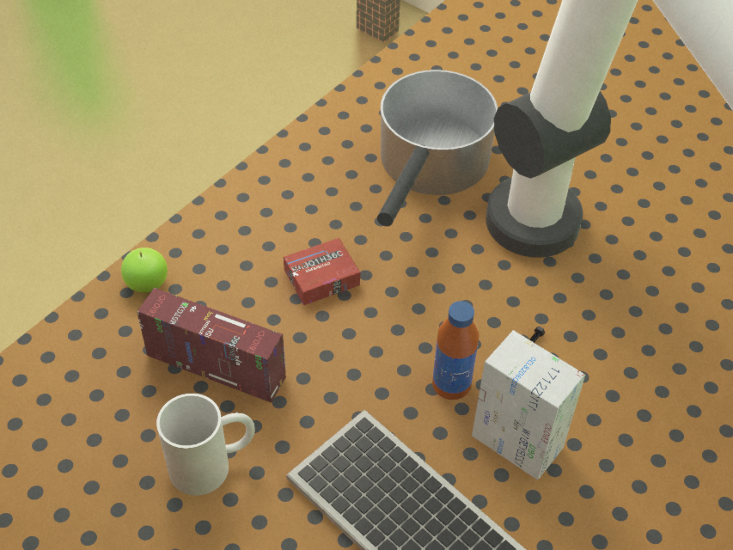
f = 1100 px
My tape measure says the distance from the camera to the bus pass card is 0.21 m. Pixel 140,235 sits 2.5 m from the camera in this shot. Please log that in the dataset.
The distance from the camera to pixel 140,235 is 2.5 m.
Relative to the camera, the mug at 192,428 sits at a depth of 1.28 m.
